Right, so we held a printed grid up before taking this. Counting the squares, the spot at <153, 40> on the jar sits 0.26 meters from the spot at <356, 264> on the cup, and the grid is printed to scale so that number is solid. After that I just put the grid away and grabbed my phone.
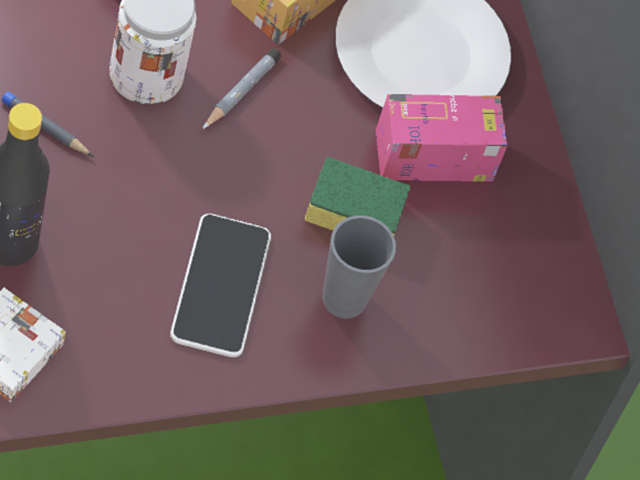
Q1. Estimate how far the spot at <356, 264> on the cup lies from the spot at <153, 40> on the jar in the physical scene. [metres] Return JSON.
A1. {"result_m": 0.26}

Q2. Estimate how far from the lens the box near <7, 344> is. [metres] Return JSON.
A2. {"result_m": 2.35}

